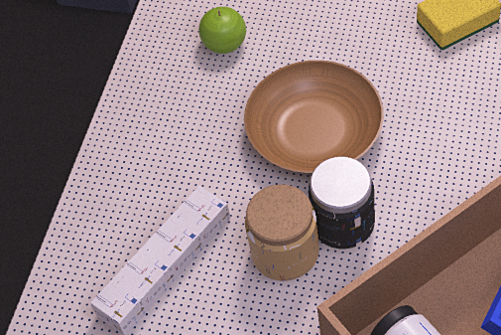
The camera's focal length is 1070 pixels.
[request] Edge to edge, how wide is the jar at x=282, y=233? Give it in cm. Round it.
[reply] 8 centimeters
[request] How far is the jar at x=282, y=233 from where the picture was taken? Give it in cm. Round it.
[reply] 125 centimeters
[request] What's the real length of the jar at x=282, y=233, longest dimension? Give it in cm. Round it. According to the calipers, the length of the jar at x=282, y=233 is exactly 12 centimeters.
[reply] 12 centimeters
